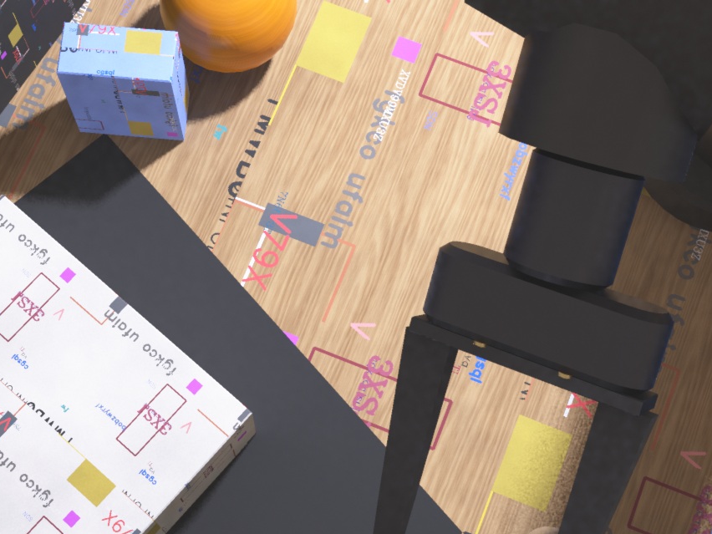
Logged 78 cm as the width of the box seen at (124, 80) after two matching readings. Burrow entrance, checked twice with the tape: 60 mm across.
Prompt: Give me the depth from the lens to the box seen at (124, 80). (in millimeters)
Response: 732 mm

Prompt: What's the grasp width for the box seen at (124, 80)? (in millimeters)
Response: It looks closer to 78 mm, so I'd double-check that 78 cm.

